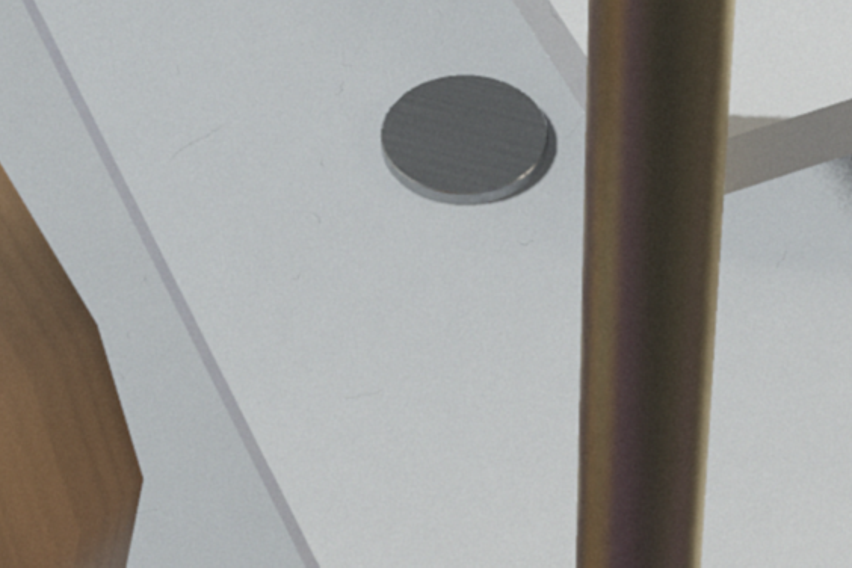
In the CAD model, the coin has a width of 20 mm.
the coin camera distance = 437 mm.
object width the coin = 20 mm.
